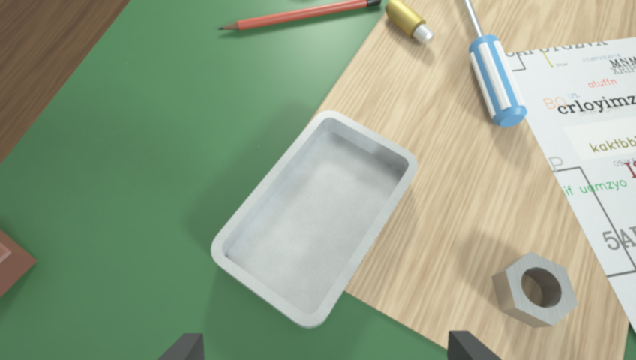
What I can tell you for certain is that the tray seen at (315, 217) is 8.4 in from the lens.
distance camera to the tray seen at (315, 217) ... 8.4 in.
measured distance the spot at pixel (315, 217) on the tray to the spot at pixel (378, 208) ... 1.5 in.
